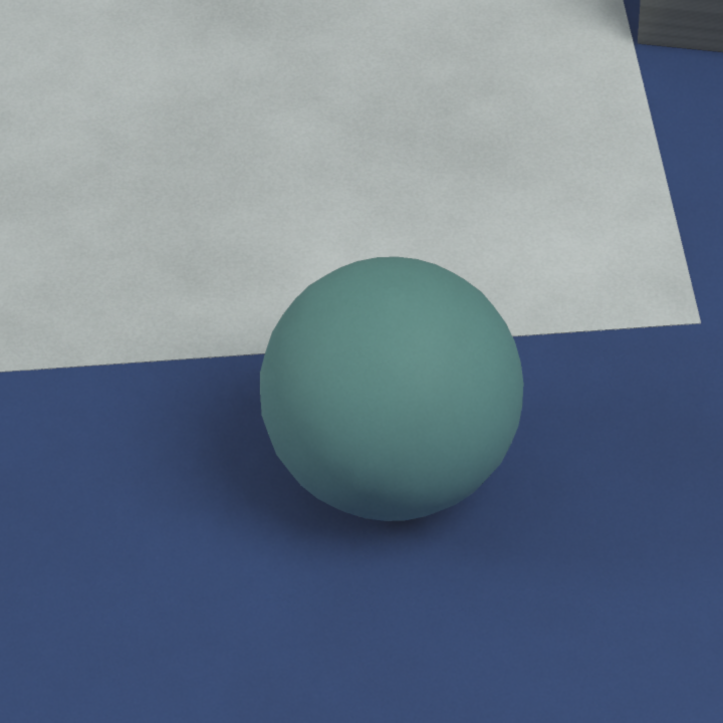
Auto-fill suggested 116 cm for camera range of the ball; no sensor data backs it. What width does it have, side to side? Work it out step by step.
Depth ≈ 95.4 cm
Opposite edges: (260, 389), (522, 389)
Apparent size = 522 - 260 = 262 px
Focal length ≈ 4470 px
Physical size = depth · apparent size / focal length = 95.4 · 262 / 4470 = 5.6 cm
